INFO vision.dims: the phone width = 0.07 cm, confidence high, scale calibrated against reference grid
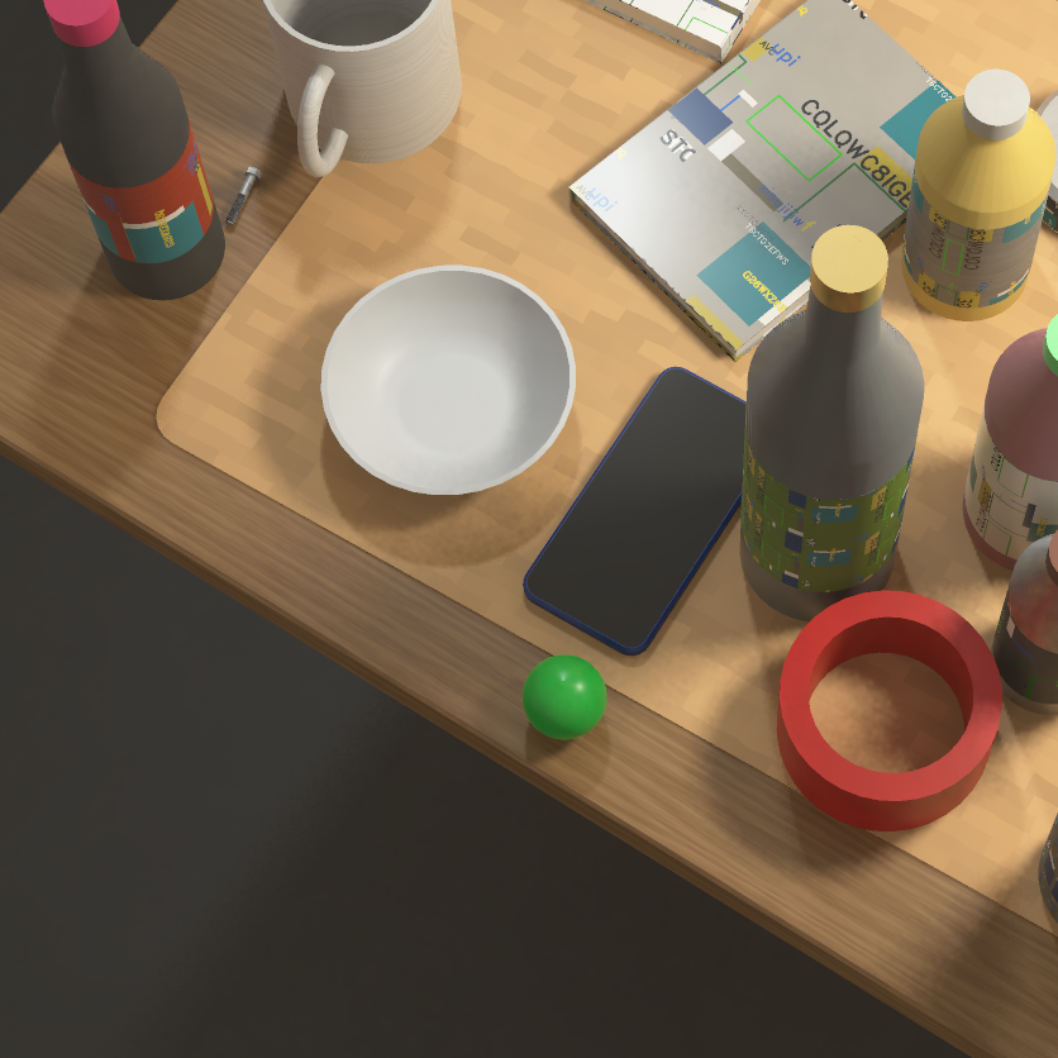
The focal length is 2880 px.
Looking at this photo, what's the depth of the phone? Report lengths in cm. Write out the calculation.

0.07 cm can't be right, so I'll go by the picture.
Actual size ≈ 6.9 cm
Edges: (594, 473), (711, 548)
Size in the image = √((711 - 594)² + (548 - 473)²) = 139 px
Distance = focal length · actual size / size in the image = 2880 · 6.9 / 139 = 143.0 cm
